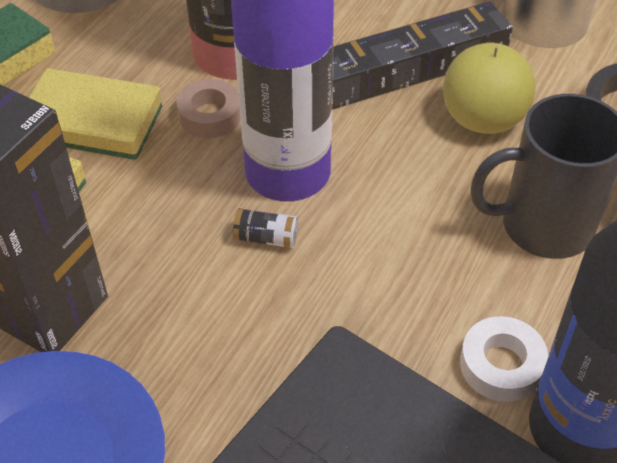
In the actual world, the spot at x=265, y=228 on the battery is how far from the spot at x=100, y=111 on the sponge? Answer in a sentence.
The distance is about 20.2cm.
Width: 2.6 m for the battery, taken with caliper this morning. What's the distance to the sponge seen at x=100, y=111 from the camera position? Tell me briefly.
Roughly 87.9cm.
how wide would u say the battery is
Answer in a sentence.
2.6 m can't be right. It looks like about 2.6cm.
